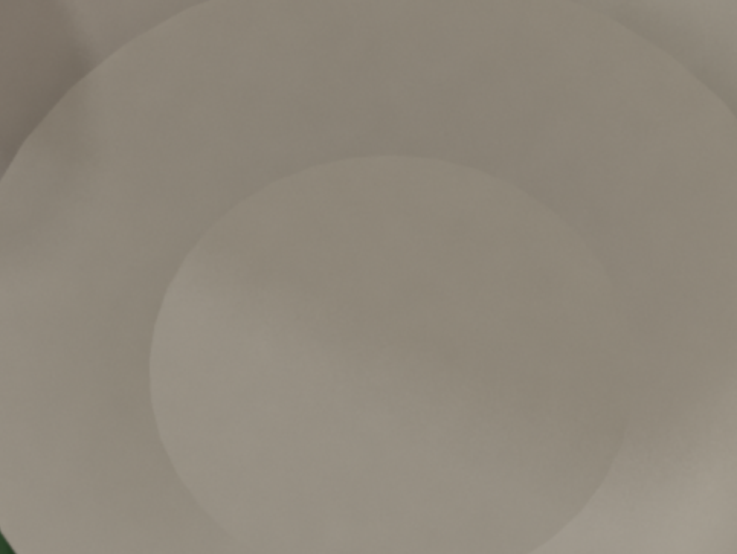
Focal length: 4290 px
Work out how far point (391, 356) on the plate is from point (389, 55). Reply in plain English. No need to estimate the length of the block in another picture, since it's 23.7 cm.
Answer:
Around 6 cm.
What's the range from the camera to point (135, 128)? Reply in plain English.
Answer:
80.2 cm or so.
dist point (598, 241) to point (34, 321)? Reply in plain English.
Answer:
Just about 10.7 cm.
